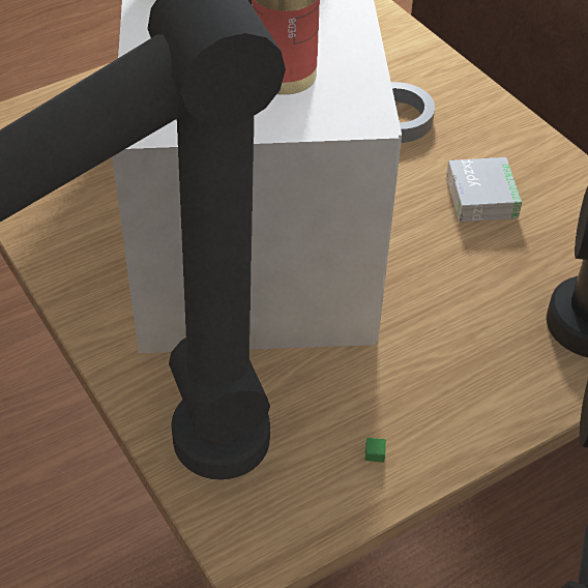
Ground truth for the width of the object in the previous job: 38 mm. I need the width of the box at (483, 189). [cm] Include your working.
Depth ≈ 139.1 cm
Edges: (450, 191), (515, 187)
Apparent size = √((515 − 450)² + (191 − 187)²) = 65 px
Focal length ≈ 1100 px
Actual size = depth × apparent size ÷ focal length = 139.1 × 65 ÷ 1100 = 8.2 cm
